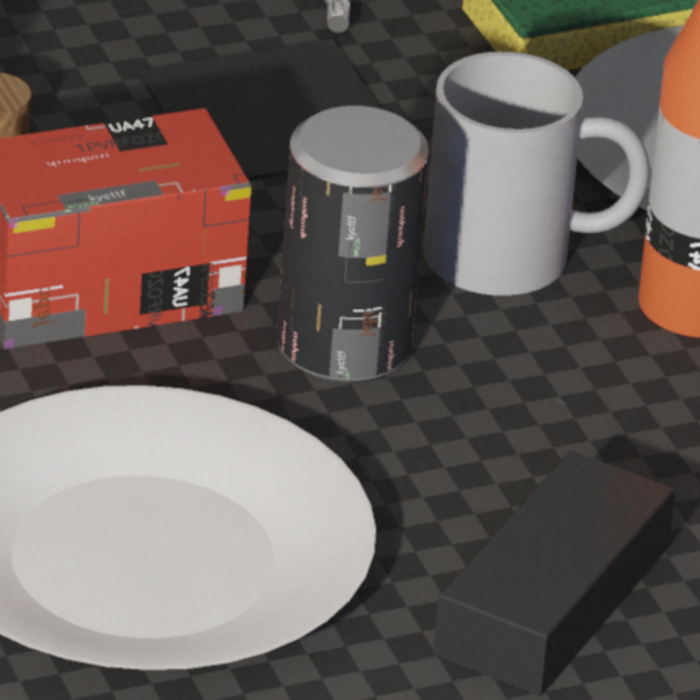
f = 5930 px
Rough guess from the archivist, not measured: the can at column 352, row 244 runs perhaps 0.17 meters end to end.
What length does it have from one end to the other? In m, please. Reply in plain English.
Along its longest axis, the can at column 352, row 244 measures 0.13 meters.
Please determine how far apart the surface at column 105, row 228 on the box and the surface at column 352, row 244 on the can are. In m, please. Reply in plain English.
As the crow flies, the surface at column 105, row 228 on the box to the surface at column 352, row 244 on the can is 0.12 meters.
